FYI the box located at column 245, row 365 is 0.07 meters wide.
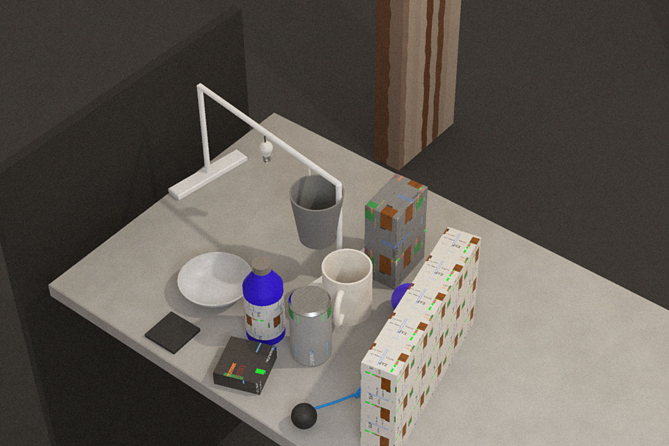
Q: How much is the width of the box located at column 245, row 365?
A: 0.07 meters
